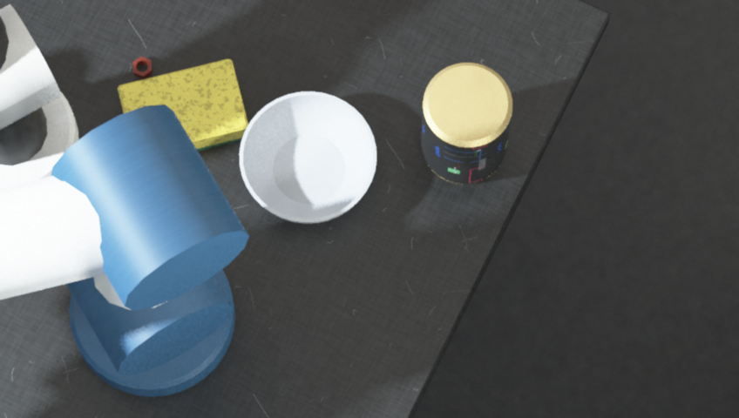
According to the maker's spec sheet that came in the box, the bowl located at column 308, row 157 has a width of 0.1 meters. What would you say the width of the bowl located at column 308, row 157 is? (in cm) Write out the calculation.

True size = 10.0 cm (as stated)
No estimate is needed, so the answer is 10.0 cm.
